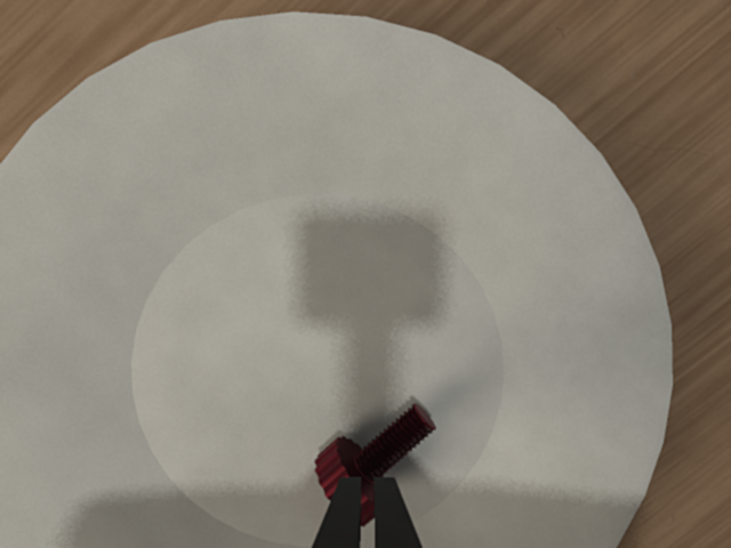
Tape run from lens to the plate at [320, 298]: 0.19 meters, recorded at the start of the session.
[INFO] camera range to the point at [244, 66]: 0.157 meters.
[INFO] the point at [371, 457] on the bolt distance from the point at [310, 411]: 0.035 meters.
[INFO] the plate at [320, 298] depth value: 0.19 meters.
